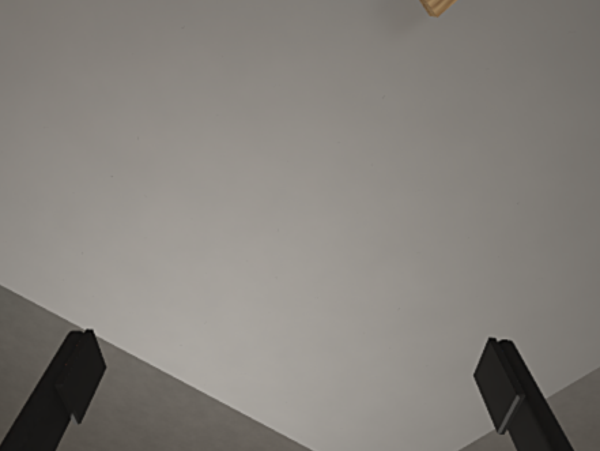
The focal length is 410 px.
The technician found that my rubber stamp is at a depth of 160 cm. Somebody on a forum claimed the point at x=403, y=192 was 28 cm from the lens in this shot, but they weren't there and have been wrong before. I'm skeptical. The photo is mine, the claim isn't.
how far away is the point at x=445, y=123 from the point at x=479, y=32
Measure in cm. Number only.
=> 6.7
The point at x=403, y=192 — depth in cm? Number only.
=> 37.4
